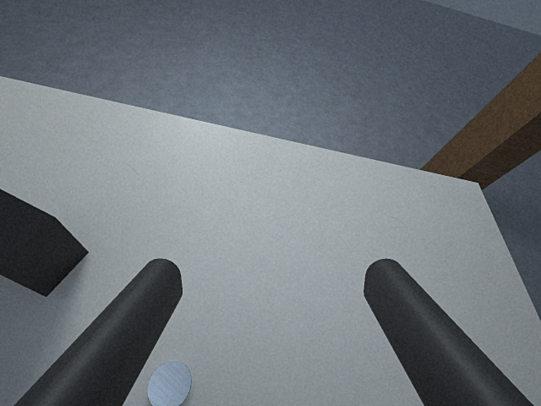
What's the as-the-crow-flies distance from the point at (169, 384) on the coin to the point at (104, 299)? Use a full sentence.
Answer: Measured point to point, the point at (169, 384) on the coin and the point at (104, 299) are 6.5 cm apart.
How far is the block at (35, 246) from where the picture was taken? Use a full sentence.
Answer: The distance between the lens and the block at (35, 246) is 13.5 cm.
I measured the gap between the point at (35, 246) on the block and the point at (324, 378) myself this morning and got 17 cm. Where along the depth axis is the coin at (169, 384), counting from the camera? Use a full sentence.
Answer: The distance between the lens and the coin at (169, 384) is 13.8 cm.
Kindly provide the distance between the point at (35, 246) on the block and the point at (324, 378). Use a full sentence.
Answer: The direct distance between the point at (35, 246) on the block and the point at (324, 378) works out to 17 cm.
